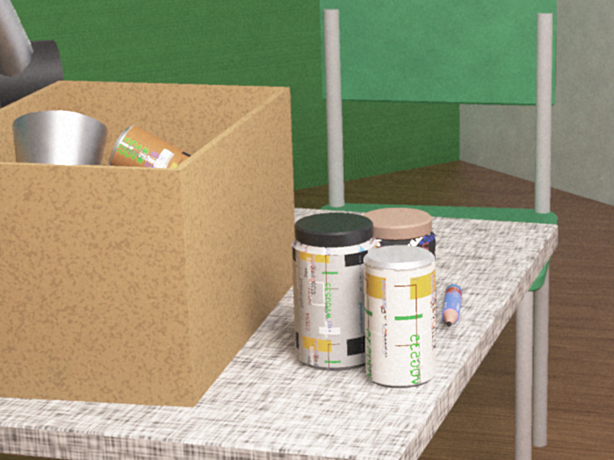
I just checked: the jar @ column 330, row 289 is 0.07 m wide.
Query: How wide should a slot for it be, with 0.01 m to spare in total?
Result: 0.08 m.
